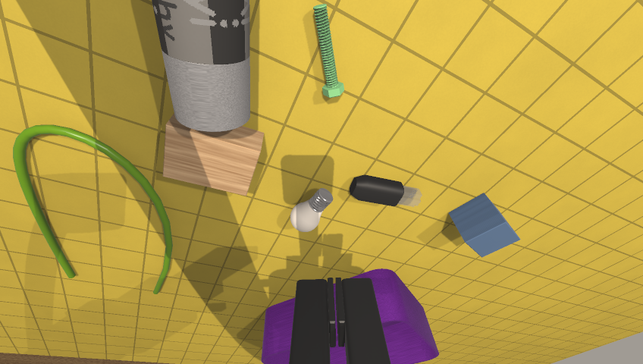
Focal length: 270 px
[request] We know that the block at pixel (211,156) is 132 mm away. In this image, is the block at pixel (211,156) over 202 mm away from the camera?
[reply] No
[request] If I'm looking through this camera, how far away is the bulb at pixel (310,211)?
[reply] 167 mm
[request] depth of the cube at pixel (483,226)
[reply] 176 mm
